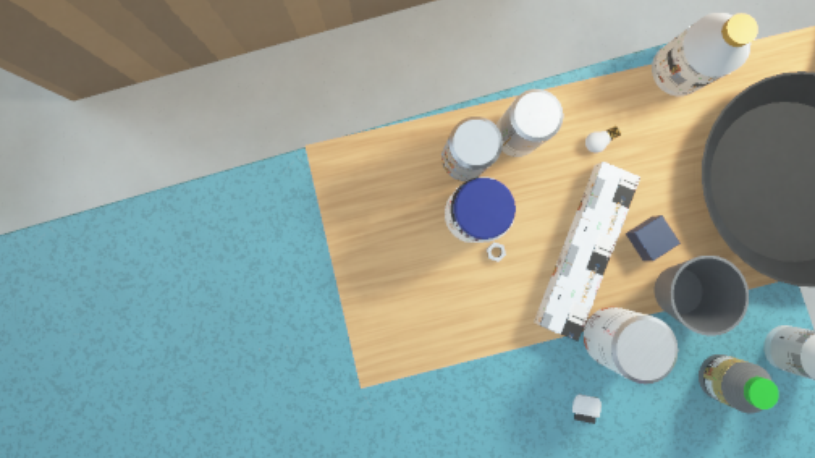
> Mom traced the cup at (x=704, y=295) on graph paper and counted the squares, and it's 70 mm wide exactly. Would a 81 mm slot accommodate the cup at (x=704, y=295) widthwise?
yes
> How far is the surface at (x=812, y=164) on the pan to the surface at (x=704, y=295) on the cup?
153 mm
